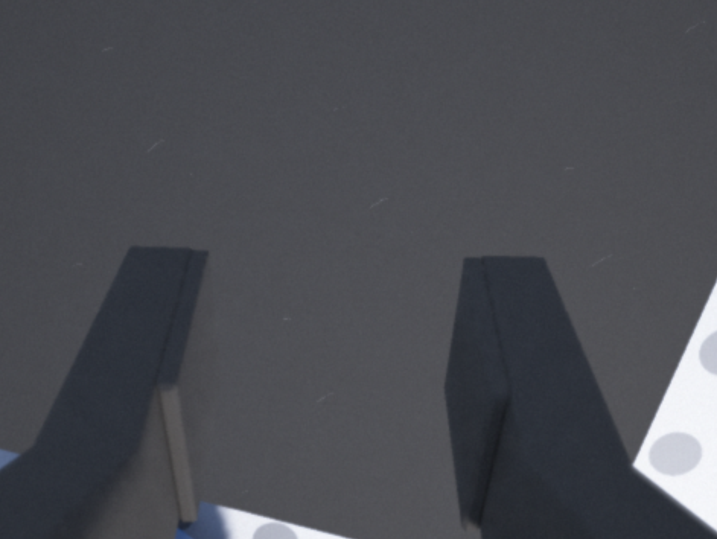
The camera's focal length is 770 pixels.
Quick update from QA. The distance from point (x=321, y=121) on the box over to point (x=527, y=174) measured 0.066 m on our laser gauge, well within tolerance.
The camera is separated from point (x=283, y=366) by 0.27 m.
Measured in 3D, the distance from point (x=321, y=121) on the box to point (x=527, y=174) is 0.066 m.
